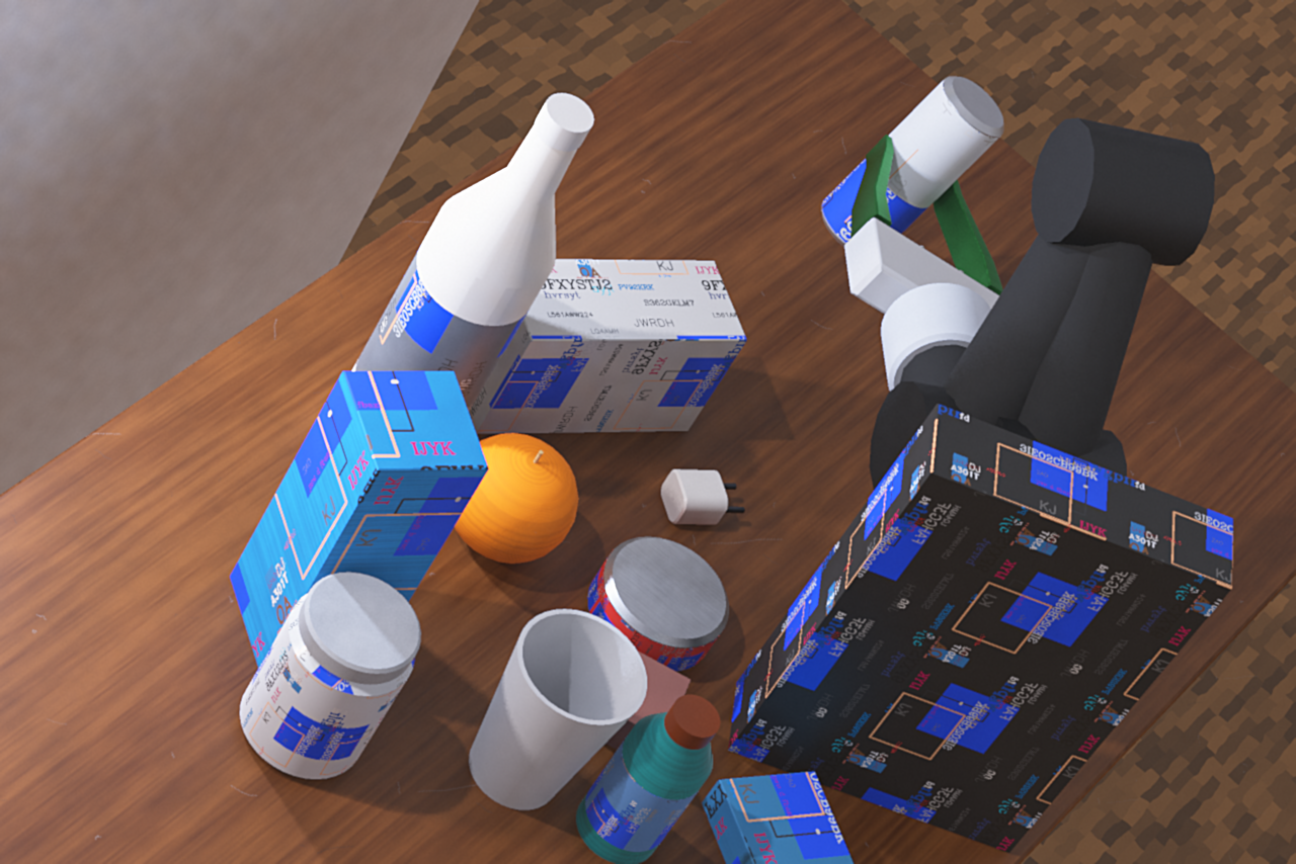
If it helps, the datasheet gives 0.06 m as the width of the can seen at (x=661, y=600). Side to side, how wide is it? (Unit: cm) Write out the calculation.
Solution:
True size = 6.0 cm (from the question)
Answer: 6.0 cm
